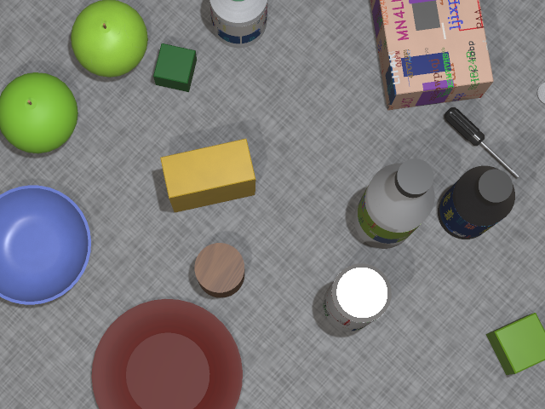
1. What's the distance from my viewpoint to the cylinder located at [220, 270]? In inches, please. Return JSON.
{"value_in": 45.4}
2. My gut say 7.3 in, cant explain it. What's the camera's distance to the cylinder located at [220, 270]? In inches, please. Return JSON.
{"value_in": 45.4}
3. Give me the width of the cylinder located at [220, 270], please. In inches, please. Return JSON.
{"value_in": 1.8}
